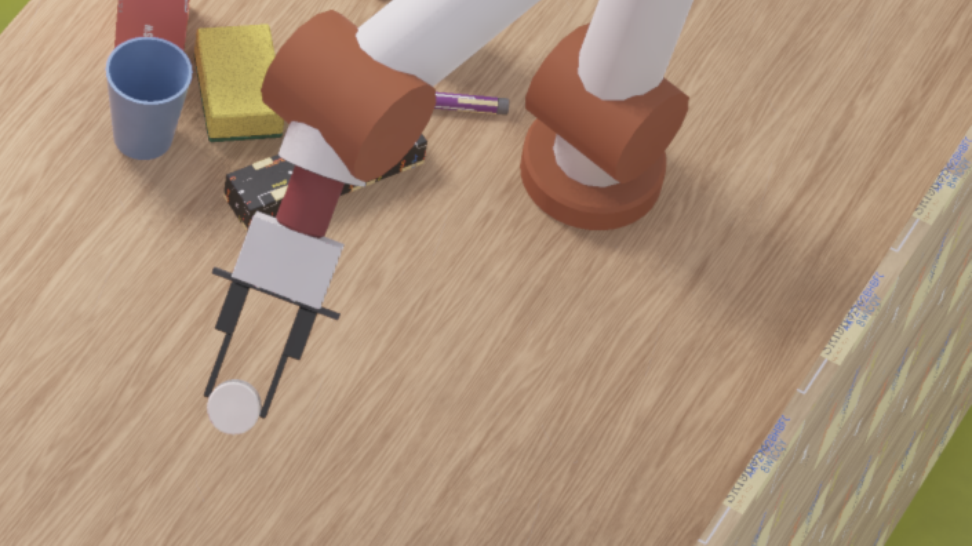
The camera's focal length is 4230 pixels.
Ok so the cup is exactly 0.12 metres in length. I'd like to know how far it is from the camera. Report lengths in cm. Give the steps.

Physical size: about 12.0 cm (from the question)
Opposite edges: (148, 37), (148, 159)
Apparent size = 159 - 37 = 122 px
Depth = focal length * physical size / apparent size = 4230 * 12.0 / 122 = 416.1 cm
